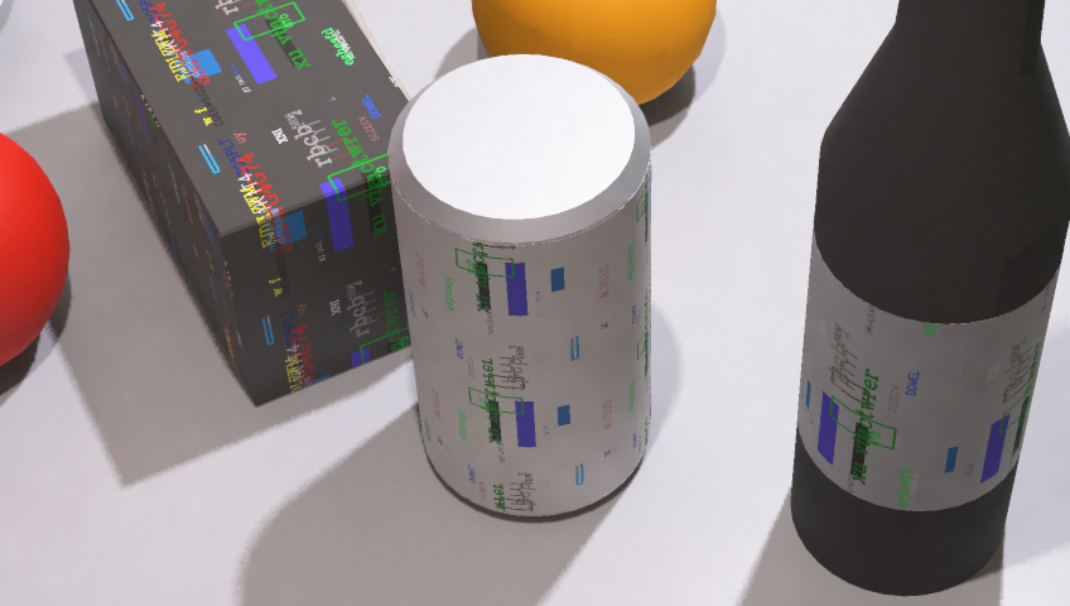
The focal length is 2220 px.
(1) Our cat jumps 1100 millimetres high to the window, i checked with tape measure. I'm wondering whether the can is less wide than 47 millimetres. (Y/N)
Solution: N
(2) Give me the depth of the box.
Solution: Relative to the camera, the box sits at a depth of 613 millimetres.
